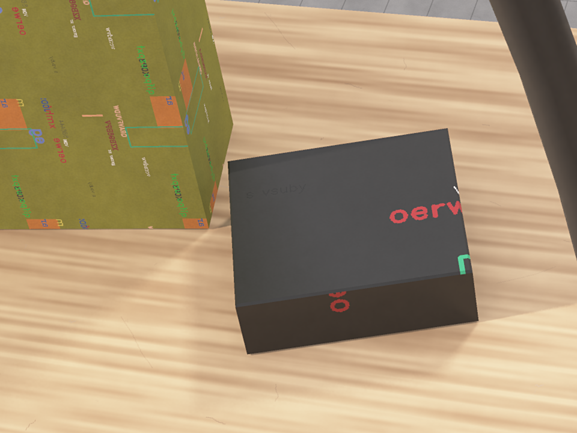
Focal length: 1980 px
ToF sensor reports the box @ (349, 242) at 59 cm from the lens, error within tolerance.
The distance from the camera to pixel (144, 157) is 61.5 cm.
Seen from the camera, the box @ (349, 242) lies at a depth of 59 cm.
